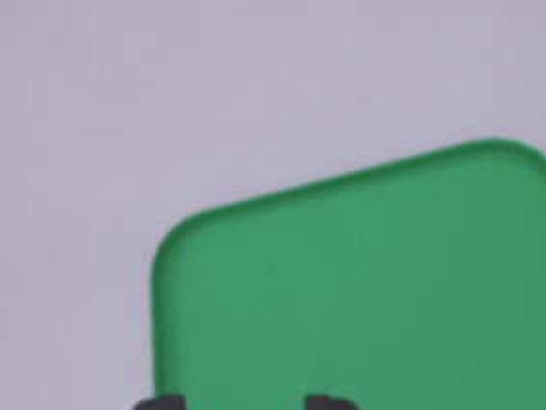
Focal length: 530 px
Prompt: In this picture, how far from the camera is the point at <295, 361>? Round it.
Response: 15 inches

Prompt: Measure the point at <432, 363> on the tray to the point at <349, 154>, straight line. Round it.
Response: 7 inches

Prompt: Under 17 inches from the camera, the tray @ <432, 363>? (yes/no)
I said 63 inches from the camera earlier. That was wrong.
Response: yes

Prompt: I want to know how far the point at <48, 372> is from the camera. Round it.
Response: 18 inches

